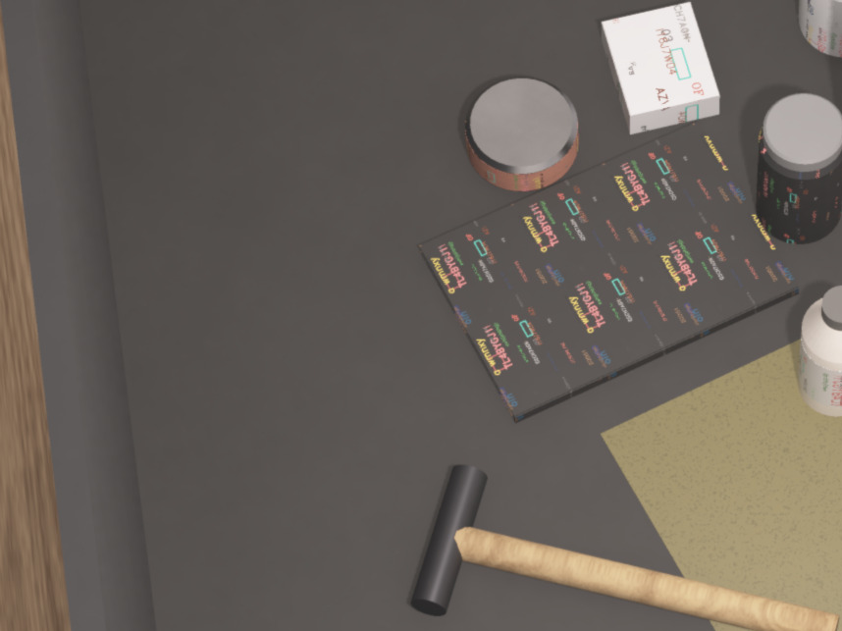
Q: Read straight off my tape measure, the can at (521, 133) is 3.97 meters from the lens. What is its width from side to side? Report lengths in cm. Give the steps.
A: Distance from the camera = 397.0 cm (your figure)
Edges: (465, 133), (577, 133)
Apparent size = 577 - 465 = 112 px
Focal length ≈ 4120 px
True size = distance from the camera × apparent size / focal length = 397.0 × 112 / 4120 = 10.8 cm
